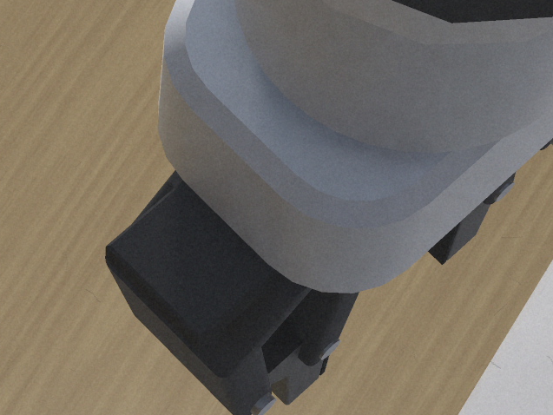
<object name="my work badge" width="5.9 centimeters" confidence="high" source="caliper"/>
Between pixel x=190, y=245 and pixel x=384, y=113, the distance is 5.1 centimeters.
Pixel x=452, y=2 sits 27.8 centimeters from the camera.
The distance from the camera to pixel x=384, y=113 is 35.4 centimeters.
